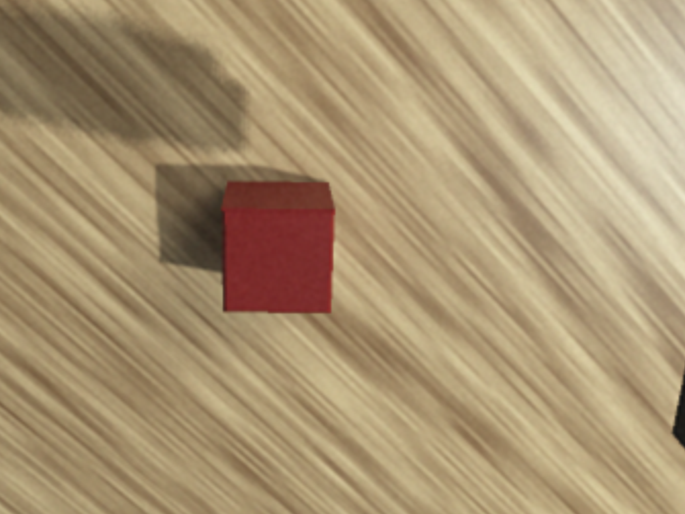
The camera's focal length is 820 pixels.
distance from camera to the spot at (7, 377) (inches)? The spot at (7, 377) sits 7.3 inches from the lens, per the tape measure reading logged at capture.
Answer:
7.3 inches.
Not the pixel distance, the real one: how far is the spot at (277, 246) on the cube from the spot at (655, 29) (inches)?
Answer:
3.4 inches.
